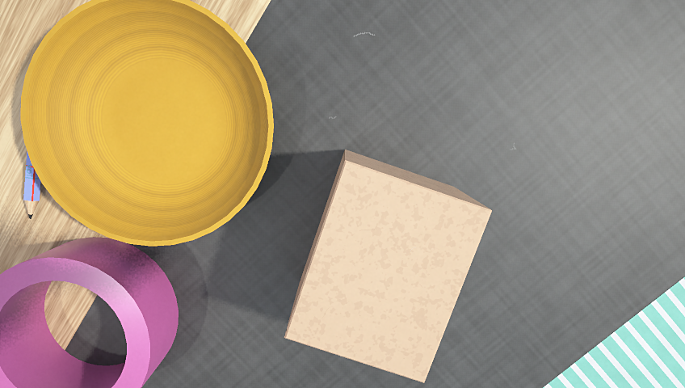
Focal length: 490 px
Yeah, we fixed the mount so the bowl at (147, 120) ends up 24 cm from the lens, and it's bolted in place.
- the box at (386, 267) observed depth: 18.6 cm
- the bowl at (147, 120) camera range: 24 cm
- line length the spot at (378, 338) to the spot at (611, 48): 17.7 cm
